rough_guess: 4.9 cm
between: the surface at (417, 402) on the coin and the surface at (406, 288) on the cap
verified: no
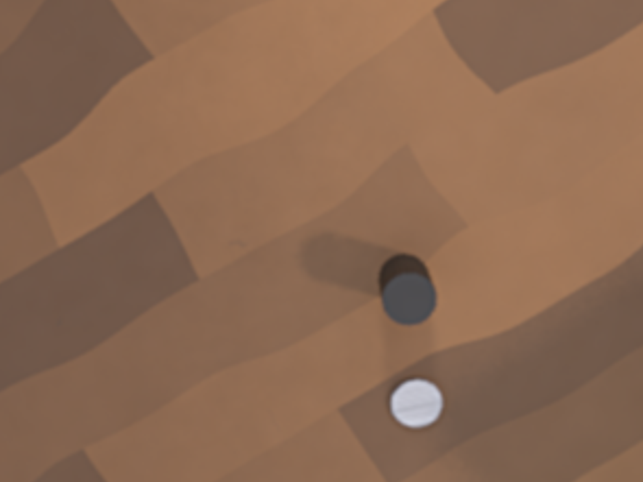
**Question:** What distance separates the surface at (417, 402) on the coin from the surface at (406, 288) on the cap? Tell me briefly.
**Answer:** I get 5.4 cm.

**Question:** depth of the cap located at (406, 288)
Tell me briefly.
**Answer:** Depth: 28.2 cm.

